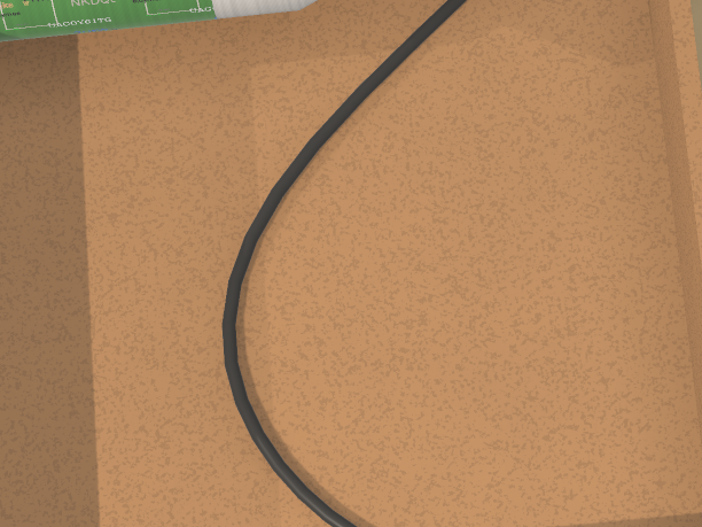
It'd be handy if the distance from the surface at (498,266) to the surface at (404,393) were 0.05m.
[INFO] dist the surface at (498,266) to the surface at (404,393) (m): 0.07
